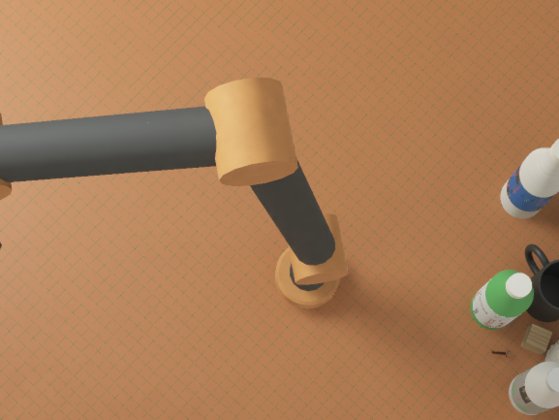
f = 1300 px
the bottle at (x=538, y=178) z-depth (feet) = 5.4
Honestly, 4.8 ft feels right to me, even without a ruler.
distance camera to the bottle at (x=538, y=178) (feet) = 5.4
